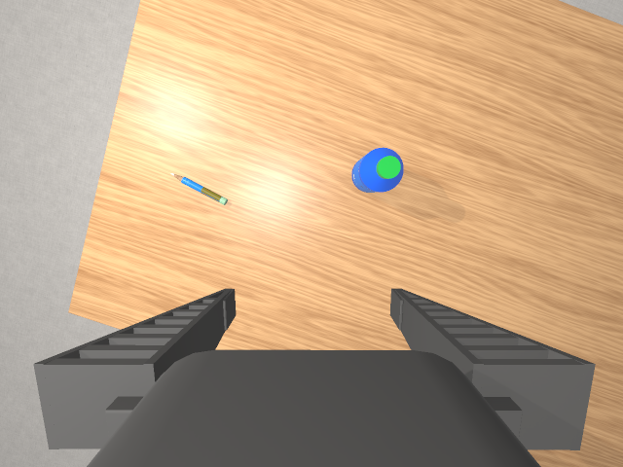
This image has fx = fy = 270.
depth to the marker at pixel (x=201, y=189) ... 19.5 in.
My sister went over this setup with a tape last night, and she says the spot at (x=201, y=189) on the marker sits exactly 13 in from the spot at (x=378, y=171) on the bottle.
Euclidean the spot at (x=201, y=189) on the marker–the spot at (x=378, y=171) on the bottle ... 13 in.
